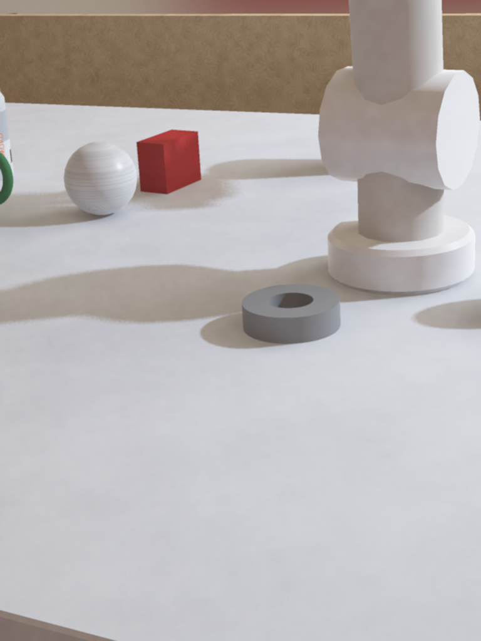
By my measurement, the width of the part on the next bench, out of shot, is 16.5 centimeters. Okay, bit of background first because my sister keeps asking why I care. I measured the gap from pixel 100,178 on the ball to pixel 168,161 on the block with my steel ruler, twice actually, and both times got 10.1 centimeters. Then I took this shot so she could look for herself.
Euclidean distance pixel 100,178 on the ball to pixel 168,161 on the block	10.1 centimeters
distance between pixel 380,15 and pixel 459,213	25.8 centimeters
